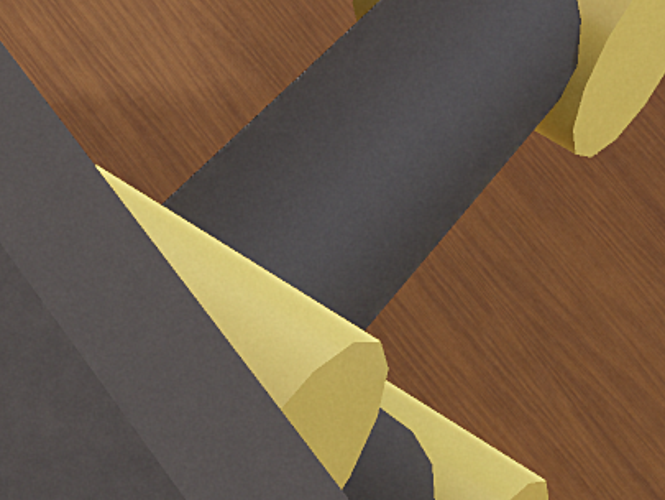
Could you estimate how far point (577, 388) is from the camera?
1112 mm.
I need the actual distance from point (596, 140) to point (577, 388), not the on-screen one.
I'd say 140 mm.
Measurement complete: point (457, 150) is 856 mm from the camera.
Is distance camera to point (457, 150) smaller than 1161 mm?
yes
